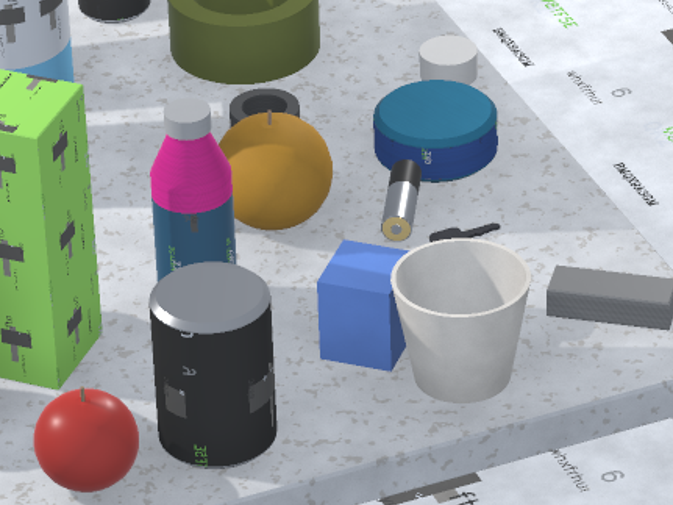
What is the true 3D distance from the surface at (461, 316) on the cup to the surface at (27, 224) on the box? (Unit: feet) Close to 0.9 feet.
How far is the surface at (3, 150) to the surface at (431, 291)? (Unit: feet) 1 foot
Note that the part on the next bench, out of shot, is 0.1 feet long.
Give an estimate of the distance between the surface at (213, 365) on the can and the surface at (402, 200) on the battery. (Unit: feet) About 1 foot, straight-line.
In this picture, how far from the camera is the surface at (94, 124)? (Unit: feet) The depth is 9.3 feet.
